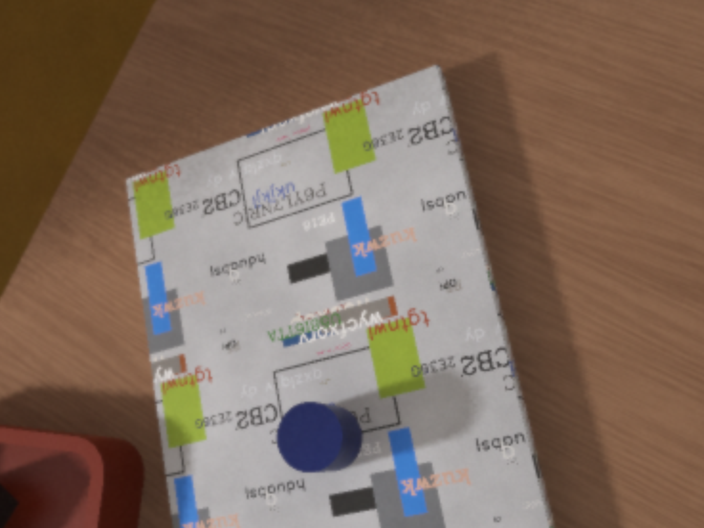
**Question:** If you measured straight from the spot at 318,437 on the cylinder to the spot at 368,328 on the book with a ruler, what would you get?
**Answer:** Roughly 56mm in a straight line.

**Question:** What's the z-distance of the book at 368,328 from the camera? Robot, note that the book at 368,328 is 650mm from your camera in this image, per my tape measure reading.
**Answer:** 650mm, as you mentioned.

